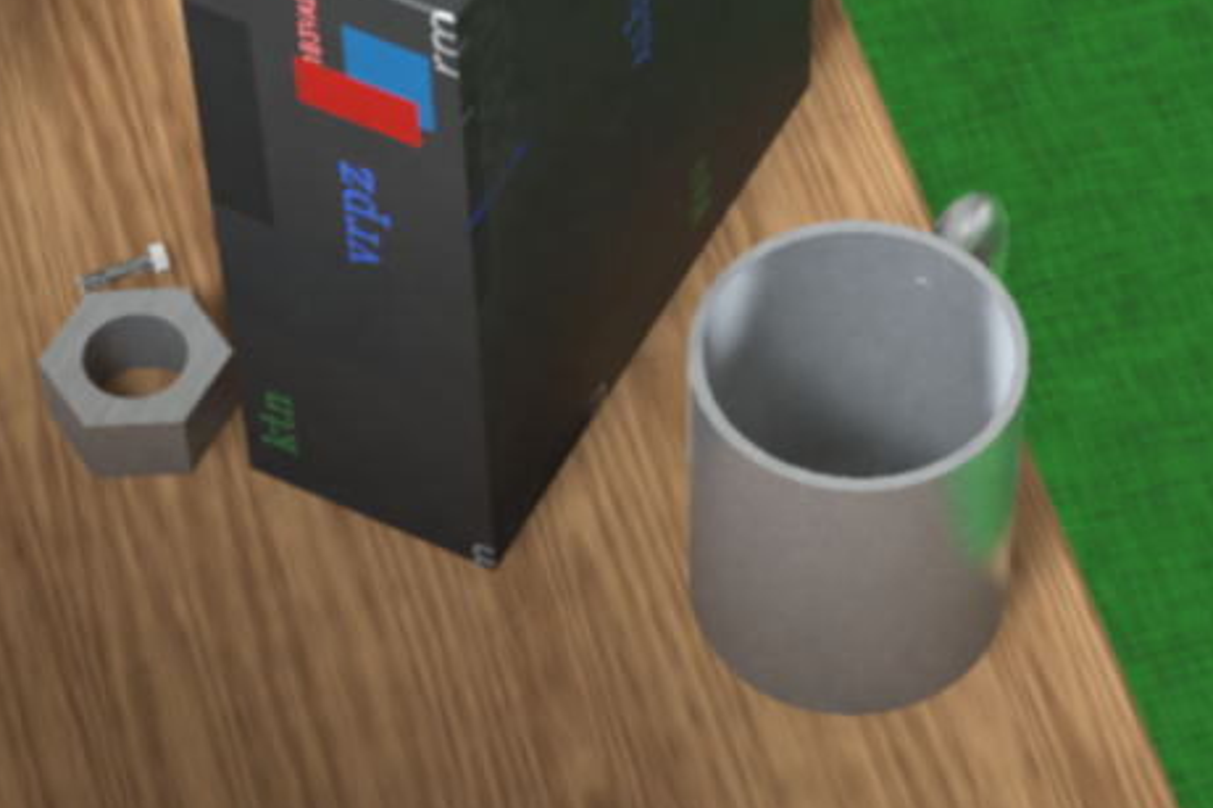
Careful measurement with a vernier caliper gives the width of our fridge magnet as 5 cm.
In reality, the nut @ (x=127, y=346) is 4.3 cm wide.
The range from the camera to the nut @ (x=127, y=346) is 102.7 cm.
